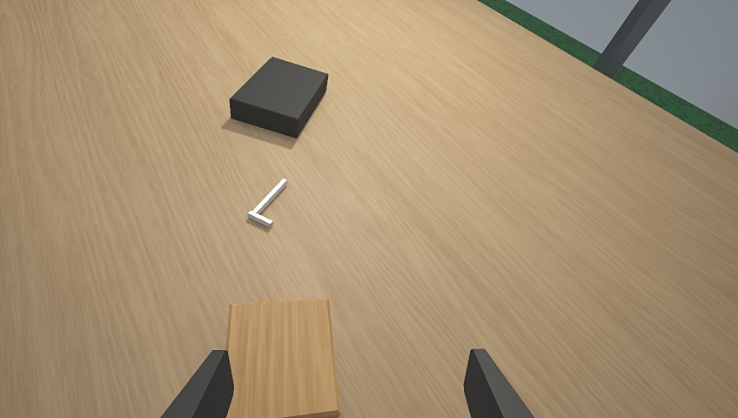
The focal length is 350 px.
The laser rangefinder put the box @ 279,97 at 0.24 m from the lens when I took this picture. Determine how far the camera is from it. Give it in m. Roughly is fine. That's given as 0.24 m.
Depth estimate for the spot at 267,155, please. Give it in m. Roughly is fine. It's 0.22 m away.
